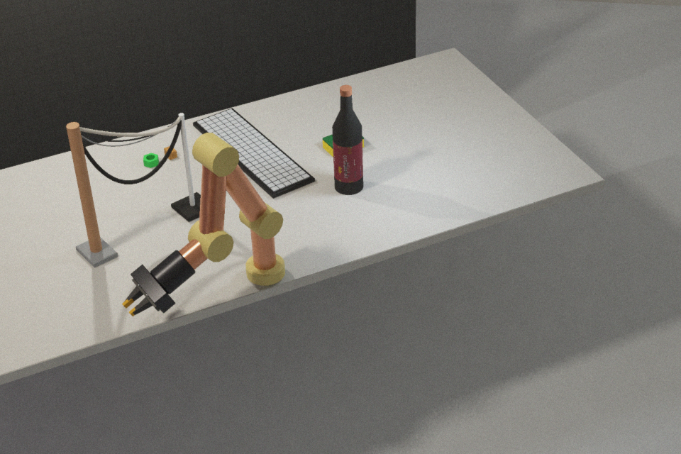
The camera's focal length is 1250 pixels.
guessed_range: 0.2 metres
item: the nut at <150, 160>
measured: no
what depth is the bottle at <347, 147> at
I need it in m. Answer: 3.2
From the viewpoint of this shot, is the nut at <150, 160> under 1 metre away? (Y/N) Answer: N.
